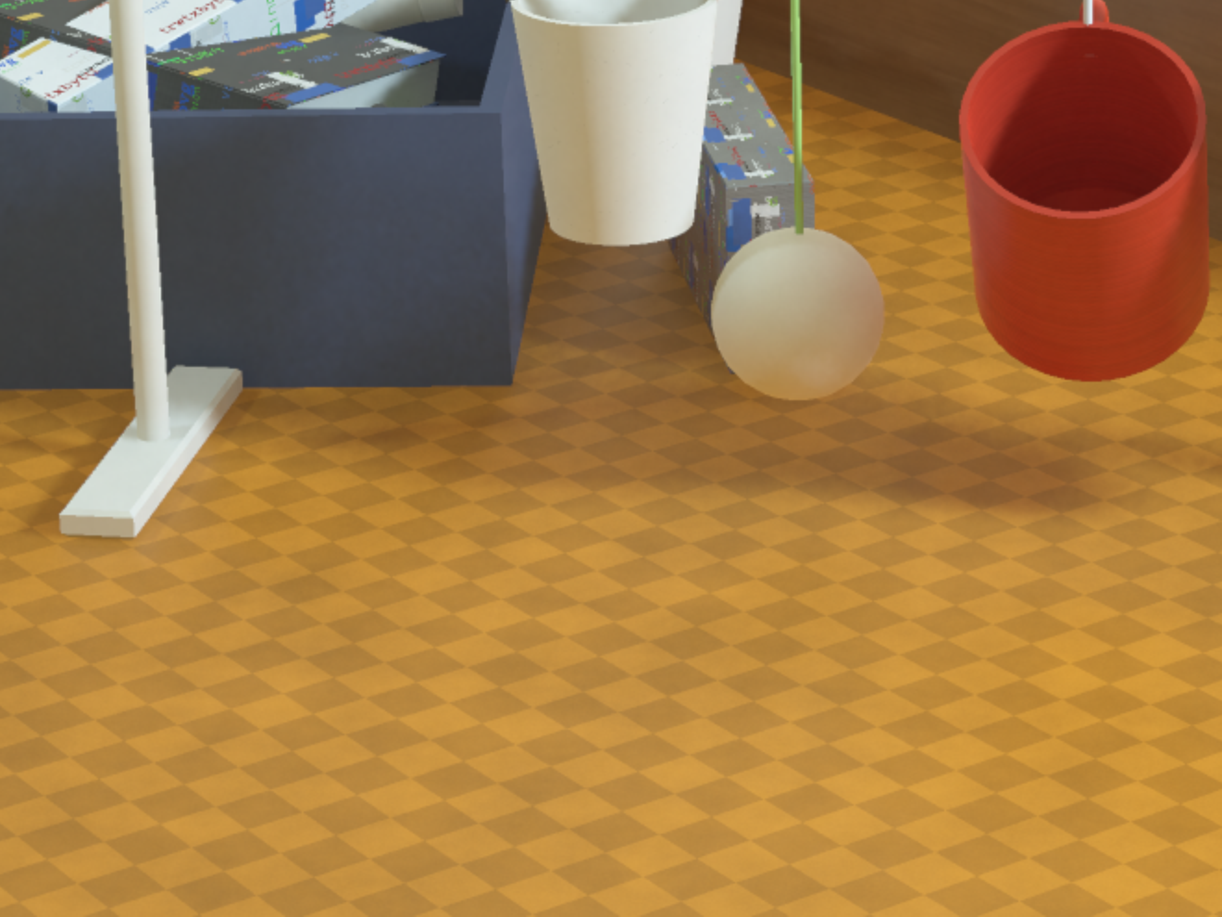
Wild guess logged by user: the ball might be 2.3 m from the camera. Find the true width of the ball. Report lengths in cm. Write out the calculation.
Distance from the camera ~ 174.3 cm
Edge pixels: (711, 314), (884, 314)
Apparent size = 884 - 711 = 173 px
Focal length ~ 4560 px
Actual size = distance from the camera * apparent size / focal length = 174.3 * 173 / 4560 = 6.6 cm
